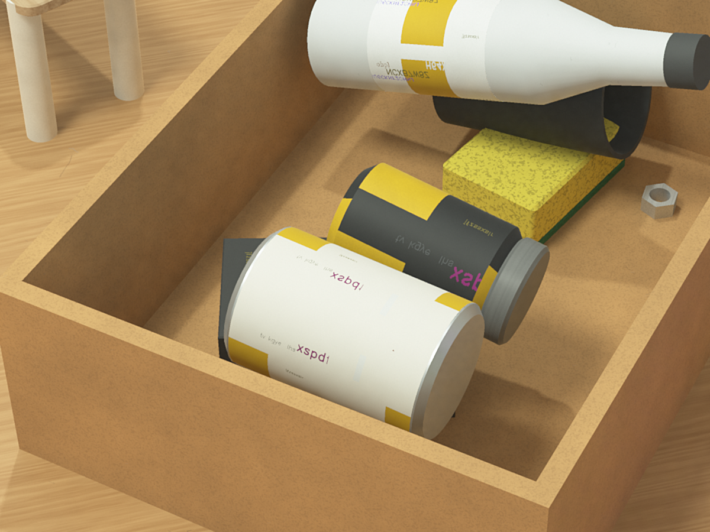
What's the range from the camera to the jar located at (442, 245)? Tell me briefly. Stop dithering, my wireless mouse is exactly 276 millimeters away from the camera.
Depth: 1030 millimeters.
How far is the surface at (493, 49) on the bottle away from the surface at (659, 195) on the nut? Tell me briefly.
Approximately 161 millimeters.
